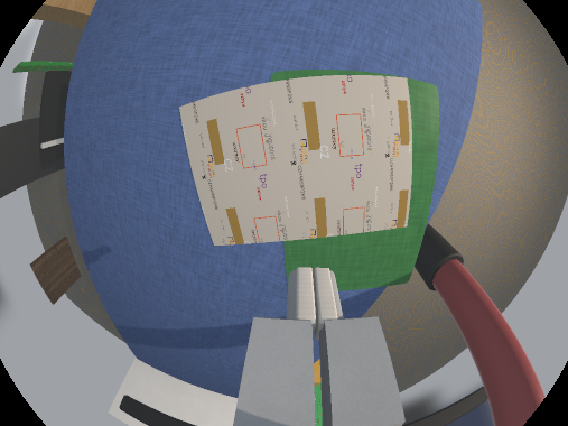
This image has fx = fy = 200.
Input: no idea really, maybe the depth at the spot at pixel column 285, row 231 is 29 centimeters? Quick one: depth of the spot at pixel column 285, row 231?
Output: About 27.5 centimeters.
